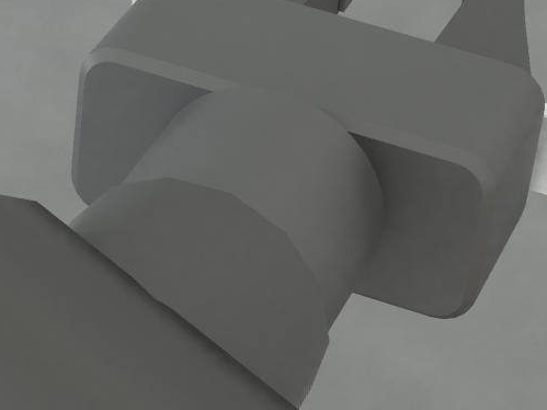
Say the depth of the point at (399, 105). 614 millimeters.
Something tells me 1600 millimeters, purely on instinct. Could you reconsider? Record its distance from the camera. Somewhere near 614 millimeters.
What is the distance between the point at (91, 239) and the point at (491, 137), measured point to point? I get 108 millimeters.
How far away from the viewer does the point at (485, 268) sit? It's 621 millimeters away.
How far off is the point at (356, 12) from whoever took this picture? It's roughly 2084 millimeters from the lens.
